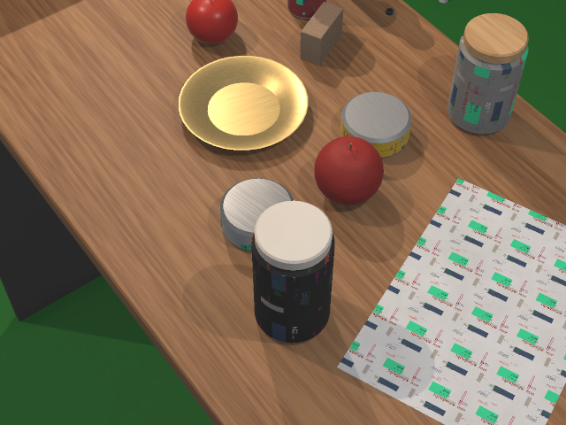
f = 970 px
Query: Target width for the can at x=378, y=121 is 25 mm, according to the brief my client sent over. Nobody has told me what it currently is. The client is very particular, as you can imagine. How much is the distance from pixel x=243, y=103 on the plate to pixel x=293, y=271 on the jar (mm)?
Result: 372 mm.
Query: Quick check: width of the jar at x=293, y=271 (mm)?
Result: 77 mm.
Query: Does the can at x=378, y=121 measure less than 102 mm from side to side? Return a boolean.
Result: True
